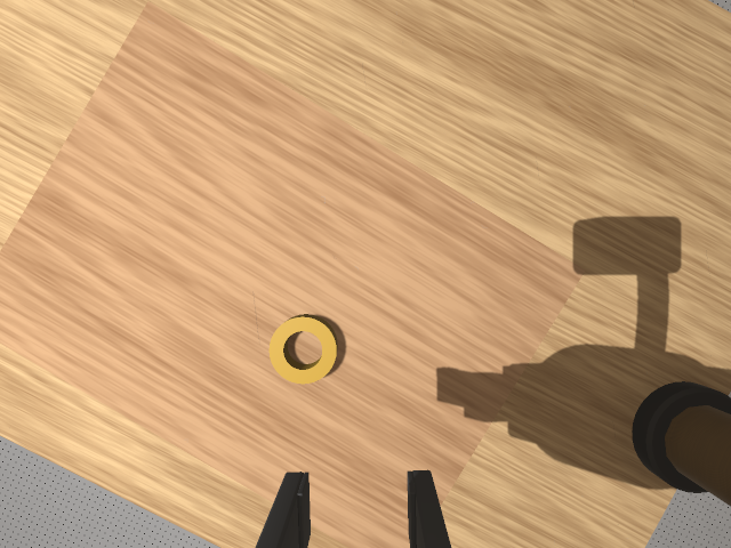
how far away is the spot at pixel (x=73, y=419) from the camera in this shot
0.343 m
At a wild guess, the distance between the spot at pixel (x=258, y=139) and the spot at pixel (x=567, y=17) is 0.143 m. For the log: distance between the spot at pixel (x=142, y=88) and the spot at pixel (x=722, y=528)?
1.931 m
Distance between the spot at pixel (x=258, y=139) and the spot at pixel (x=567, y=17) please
0.285 m
